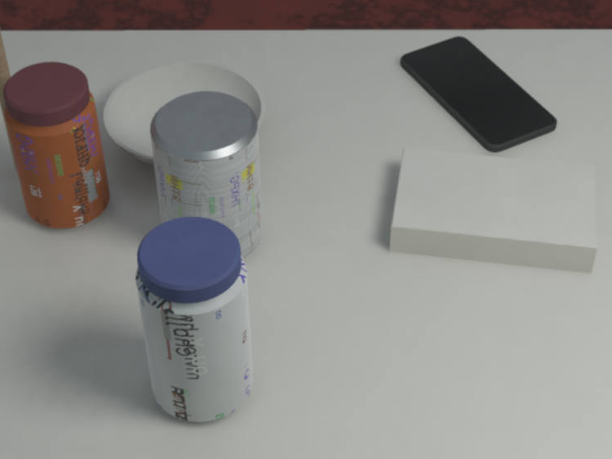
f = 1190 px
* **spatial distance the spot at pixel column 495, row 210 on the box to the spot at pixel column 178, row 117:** 24 centimeters
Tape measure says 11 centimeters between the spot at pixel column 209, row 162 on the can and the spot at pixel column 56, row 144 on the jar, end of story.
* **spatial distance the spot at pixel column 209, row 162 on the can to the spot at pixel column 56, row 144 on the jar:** 11 centimeters
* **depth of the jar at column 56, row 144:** 77 centimeters
